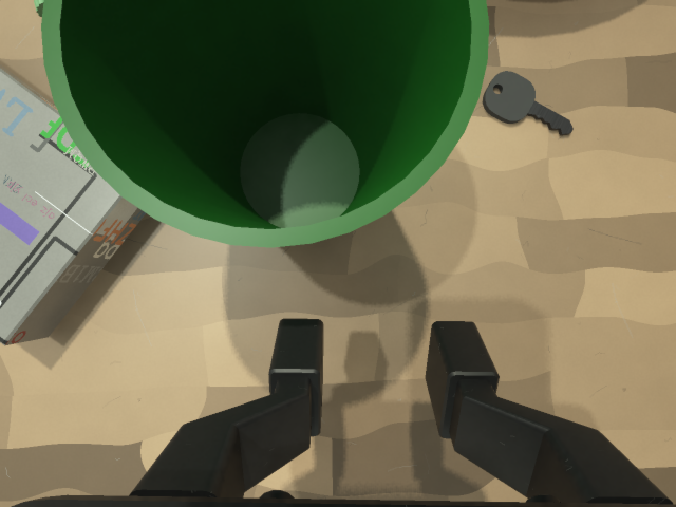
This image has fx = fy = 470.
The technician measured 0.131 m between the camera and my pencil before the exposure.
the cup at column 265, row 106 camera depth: 0.169 m
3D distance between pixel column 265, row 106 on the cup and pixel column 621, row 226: 0.148 m
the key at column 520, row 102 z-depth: 0.185 m
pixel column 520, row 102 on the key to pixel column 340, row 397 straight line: 0.136 m
